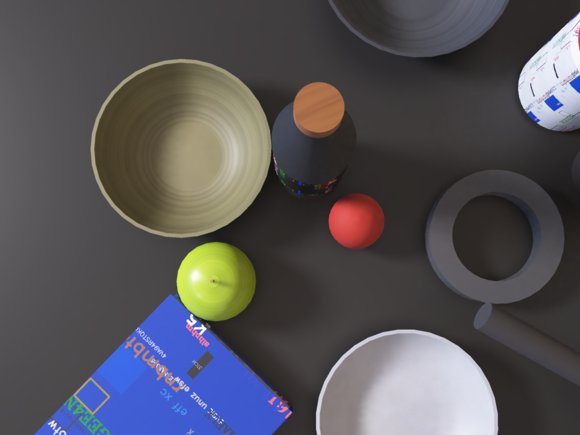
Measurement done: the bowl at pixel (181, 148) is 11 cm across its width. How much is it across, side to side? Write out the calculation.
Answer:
Real size ~ 11.0 cm, as given
Answer: 11.0 cm
